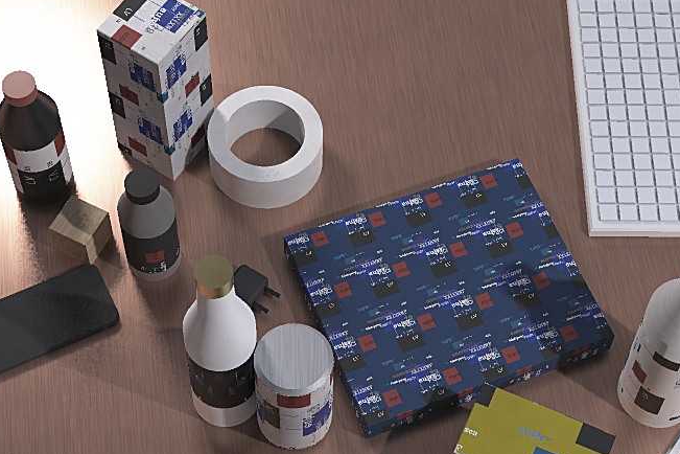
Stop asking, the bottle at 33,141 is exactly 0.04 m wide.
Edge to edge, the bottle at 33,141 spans 0.04 m.
